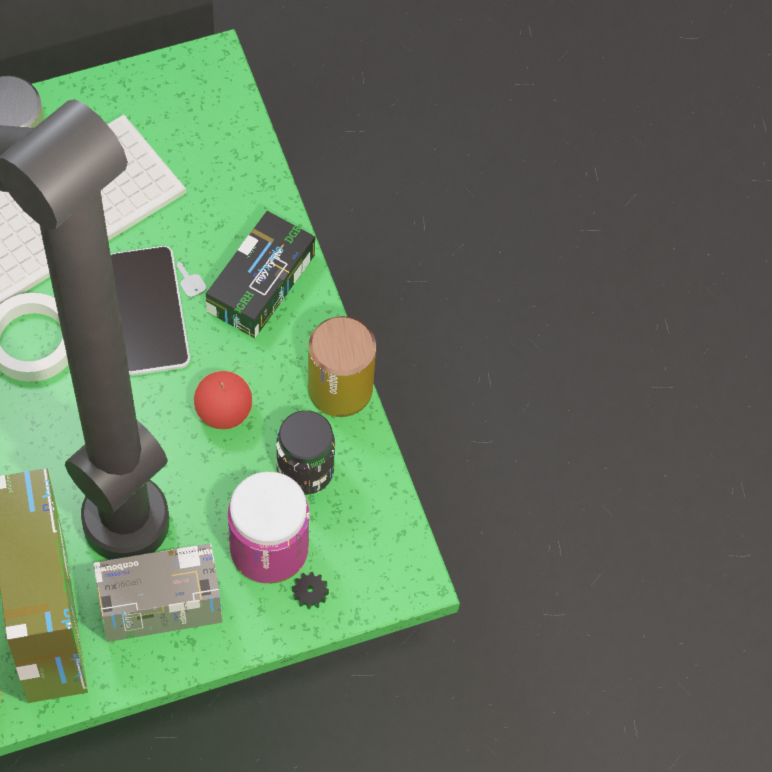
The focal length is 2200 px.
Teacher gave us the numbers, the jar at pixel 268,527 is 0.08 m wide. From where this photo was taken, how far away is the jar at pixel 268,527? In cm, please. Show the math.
Physical size = 8.0 cm, as given
Opposite edges: (228, 528), (308, 528)
Size in pixels = 308 - 228 = 80 px
Distance = focal length × physical size / size in pixels = 2200 × 8.0 / 80 = 220.0 cm
